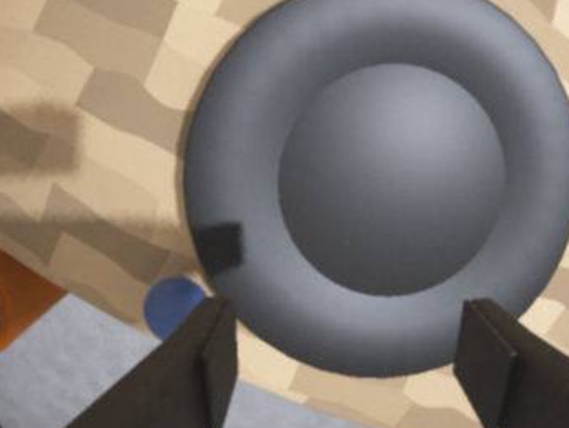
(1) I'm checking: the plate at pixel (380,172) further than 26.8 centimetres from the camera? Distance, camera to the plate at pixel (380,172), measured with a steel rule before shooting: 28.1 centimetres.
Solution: yes
